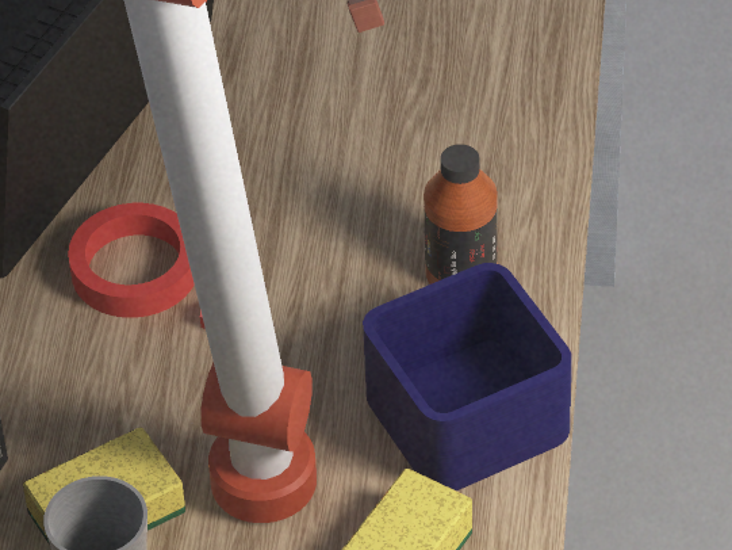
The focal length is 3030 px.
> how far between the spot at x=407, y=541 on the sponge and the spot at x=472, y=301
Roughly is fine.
22cm
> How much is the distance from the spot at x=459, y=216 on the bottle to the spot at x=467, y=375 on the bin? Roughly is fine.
12cm
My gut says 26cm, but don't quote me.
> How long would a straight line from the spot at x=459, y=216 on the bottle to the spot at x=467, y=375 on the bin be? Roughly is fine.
12cm
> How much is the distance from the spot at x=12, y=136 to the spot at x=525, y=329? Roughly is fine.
42cm
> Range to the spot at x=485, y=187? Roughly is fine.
234cm
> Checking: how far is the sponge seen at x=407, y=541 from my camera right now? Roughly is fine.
219cm
